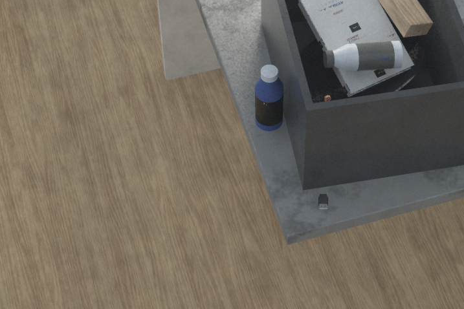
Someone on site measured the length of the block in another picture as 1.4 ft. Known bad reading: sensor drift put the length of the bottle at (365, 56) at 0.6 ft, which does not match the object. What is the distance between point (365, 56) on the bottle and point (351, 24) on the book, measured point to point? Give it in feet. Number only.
0.3
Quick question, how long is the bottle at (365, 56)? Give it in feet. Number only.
0.5
